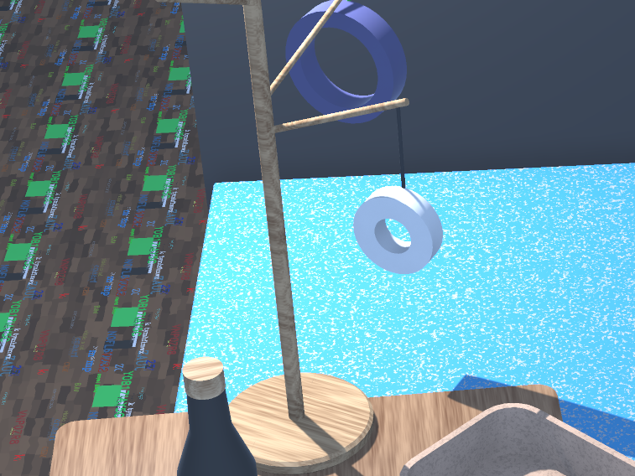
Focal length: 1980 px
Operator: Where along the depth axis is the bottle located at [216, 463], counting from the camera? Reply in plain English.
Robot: The bottle located at [216, 463] has a depth from the camera of 4.8 ft.
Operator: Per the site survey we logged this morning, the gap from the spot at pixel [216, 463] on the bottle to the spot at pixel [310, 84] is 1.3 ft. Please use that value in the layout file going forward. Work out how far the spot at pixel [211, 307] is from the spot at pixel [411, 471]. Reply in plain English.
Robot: As the crow flies, the spot at pixel [211, 307] to the spot at pixel [411, 471] is 1.3 ft.
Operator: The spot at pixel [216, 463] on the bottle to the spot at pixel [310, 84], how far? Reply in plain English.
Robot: Taking depth into account, the spot at pixel [216, 463] on the bottle and the spot at pixel [310, 84] are 1.3 ft apart.
